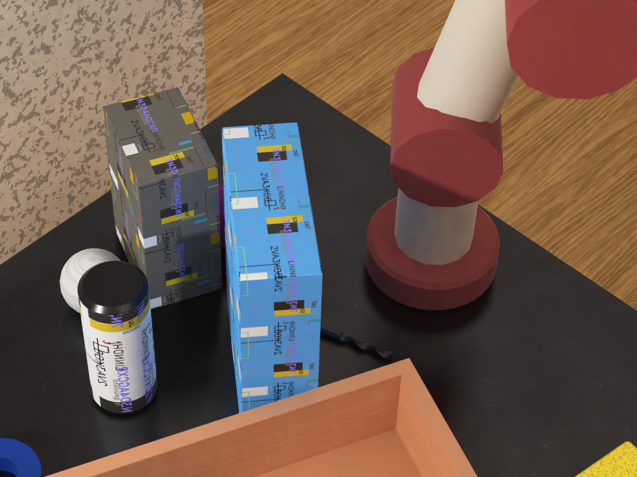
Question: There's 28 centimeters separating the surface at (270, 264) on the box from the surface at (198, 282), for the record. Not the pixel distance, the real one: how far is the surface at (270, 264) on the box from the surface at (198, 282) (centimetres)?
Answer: 28 centimeters.

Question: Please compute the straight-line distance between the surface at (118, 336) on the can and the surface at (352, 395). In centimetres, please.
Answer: Around 21 centimeters.

